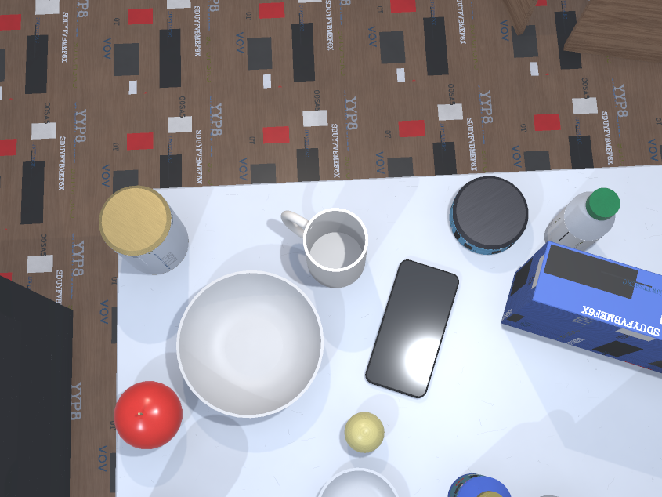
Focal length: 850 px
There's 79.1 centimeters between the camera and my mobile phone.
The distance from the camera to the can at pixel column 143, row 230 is 86.7 centimeters.
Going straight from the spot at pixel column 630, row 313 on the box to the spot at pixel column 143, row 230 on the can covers 48.1 centimeters.
